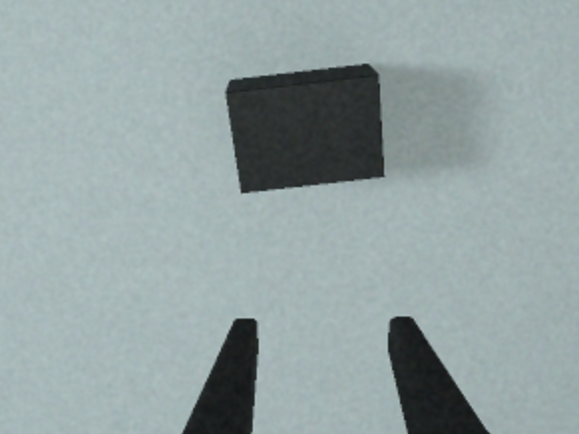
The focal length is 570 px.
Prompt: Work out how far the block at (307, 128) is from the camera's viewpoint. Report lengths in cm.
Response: 25.4 cm

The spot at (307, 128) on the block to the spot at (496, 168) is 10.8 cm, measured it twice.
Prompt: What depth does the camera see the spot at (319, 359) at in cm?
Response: 33.8 cm

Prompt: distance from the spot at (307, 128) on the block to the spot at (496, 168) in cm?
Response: 10.8 cm

